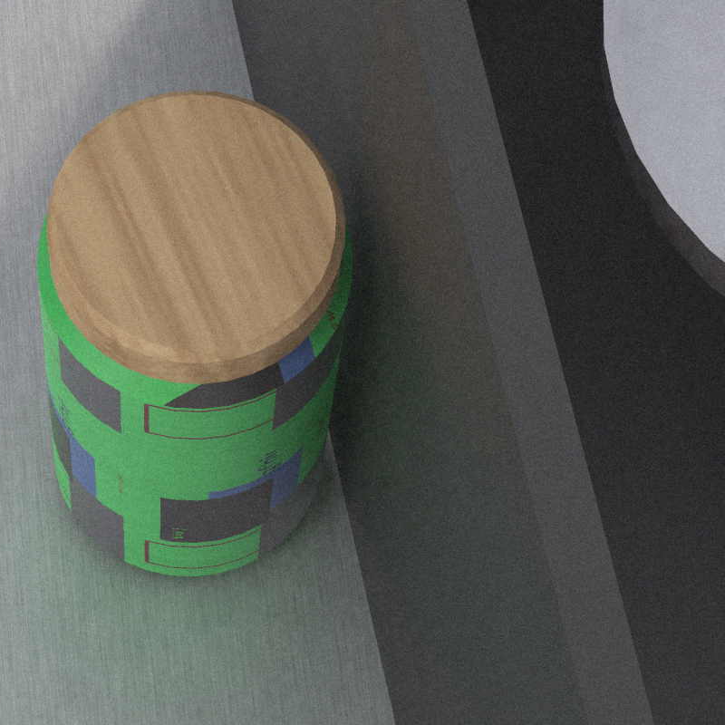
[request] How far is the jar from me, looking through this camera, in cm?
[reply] Around 56.9 centimeters.
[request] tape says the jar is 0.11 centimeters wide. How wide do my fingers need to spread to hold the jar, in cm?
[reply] Roughly 6 centimeters. The 0.11 centimeters figure must have the wrong number or unit.
